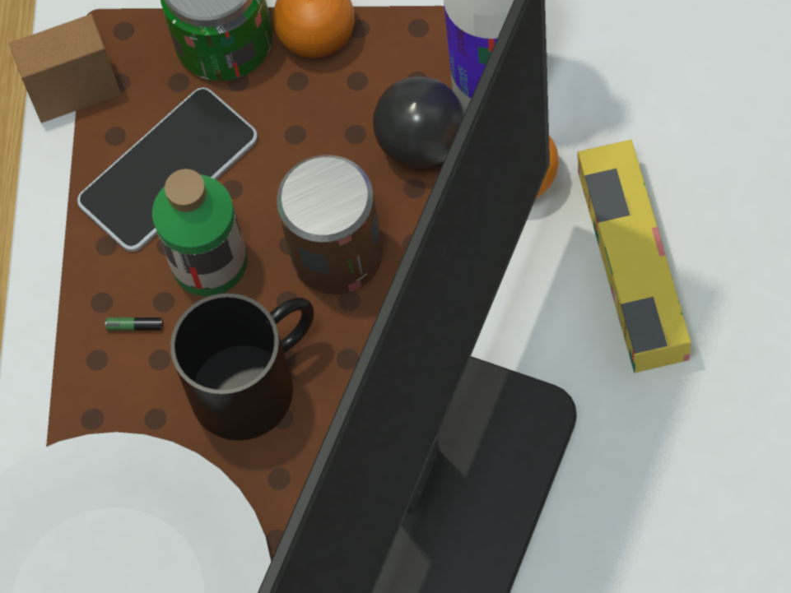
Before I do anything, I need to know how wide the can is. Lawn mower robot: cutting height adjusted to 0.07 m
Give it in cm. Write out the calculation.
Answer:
Depth ≈ 192.1 cm
Edges: (284, 234), (376, 215)
Size in the image = √((376 − 284)² + (234 − 215)²) = 94 px
Focal length ≈ 2510 px
Physical size = depth × size in the image / focal length = 192.1 × 94 / 2510 = 7.2 cm
